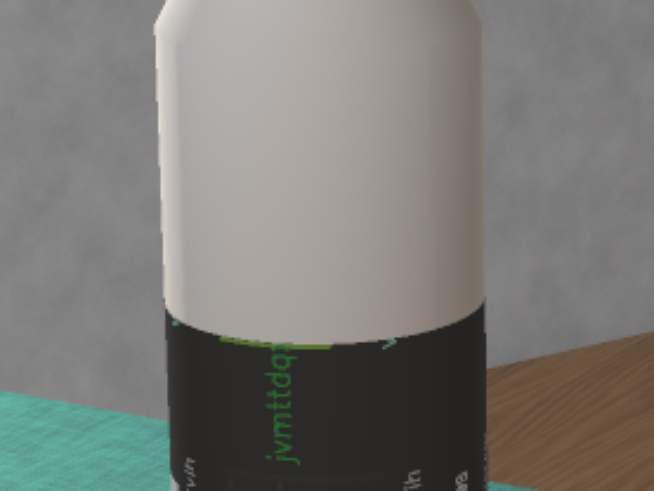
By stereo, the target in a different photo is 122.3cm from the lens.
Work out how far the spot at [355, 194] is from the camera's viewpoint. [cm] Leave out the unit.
90.5
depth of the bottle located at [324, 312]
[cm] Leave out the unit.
91.3
